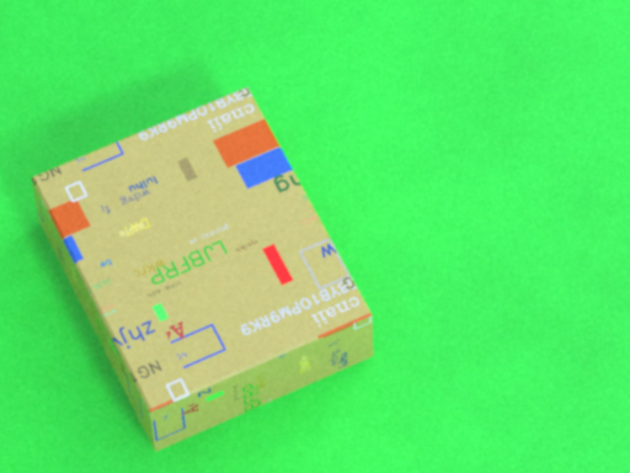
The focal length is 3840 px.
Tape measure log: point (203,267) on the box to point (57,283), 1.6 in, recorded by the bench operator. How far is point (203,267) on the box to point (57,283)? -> The segment joining point (203,267) on the box and point (57,283) has a length of 1.6 in.
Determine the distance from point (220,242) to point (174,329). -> Taking depth into account, point (220,242) and point (174,329) are 0.9 in apart.
